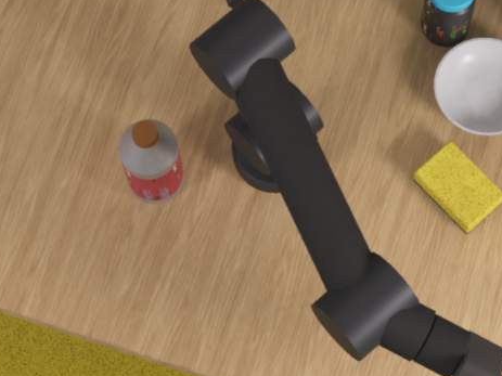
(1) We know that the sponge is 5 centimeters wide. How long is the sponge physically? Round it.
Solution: 7 centimeters
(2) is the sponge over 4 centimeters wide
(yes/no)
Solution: Yes
